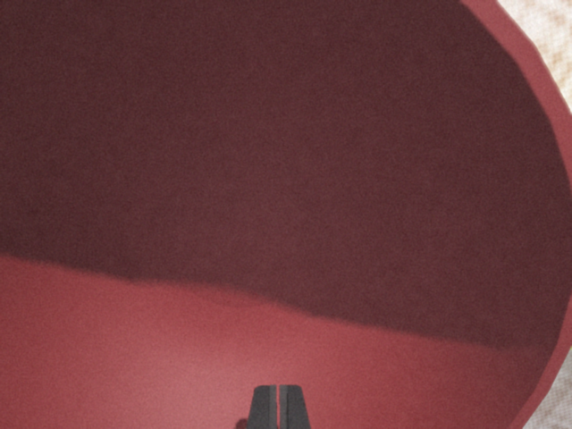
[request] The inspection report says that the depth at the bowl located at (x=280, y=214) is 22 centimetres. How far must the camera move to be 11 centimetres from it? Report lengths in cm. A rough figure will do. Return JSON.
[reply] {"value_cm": 11}
